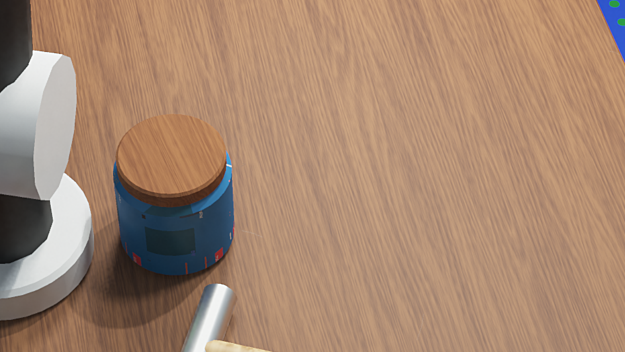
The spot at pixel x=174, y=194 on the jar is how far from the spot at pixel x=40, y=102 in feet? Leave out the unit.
0.4
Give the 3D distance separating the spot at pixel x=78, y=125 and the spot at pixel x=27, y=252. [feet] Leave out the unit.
0.6
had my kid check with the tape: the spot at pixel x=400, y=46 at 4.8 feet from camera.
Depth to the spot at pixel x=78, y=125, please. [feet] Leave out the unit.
4.6
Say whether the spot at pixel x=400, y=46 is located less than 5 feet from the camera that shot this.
Yes
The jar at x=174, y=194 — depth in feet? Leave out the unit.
4.1
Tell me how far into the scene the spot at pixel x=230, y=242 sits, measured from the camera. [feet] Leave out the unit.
4.3
